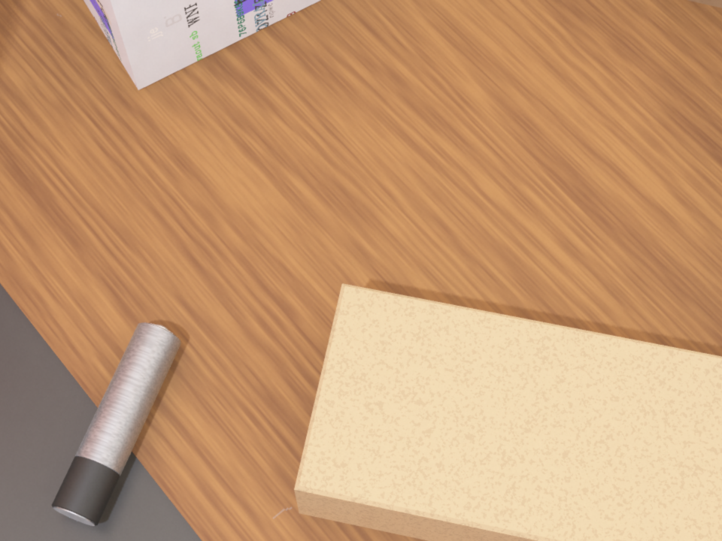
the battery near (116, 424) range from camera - 257 millimeters
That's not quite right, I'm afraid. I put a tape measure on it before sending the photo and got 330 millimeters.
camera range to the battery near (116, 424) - 330 millimeters
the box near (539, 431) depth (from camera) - 312 millimeters
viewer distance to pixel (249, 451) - 341 millimeters
